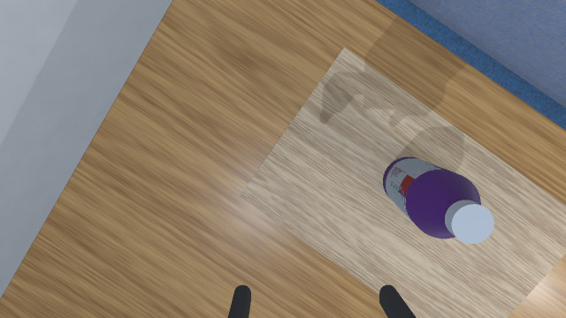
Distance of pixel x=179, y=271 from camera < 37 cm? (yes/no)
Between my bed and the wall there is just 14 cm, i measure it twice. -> No
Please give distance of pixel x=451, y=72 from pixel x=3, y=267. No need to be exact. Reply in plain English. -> The distance from pixel x=451, y=72 to pixel x=3, y=267 is 94 cm.
